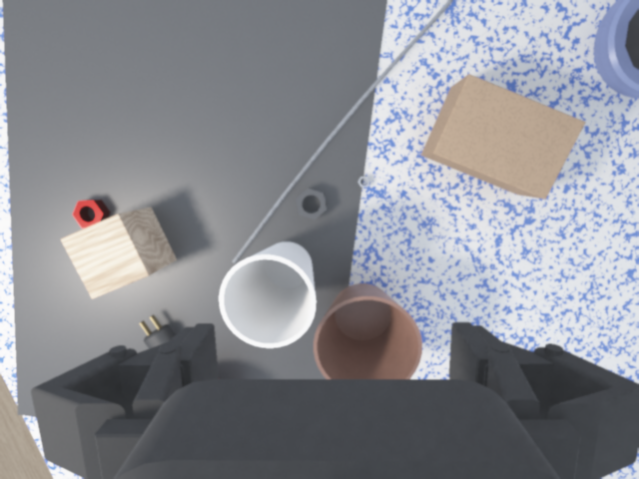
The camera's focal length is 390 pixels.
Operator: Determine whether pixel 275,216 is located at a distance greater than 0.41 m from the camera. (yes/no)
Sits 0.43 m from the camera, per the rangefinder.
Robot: yes
